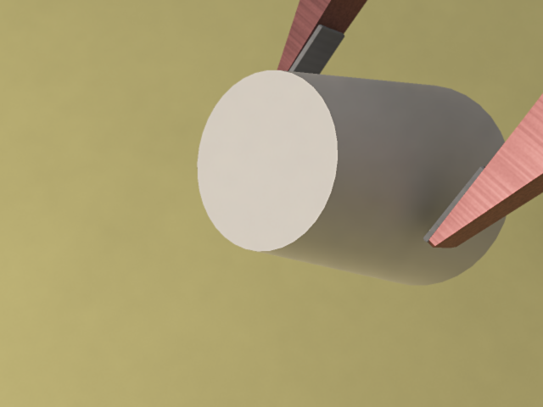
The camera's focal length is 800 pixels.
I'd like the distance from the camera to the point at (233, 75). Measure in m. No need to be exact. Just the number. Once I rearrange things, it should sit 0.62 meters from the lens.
0.47
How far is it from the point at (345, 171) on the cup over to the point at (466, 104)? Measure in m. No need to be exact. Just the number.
0.07
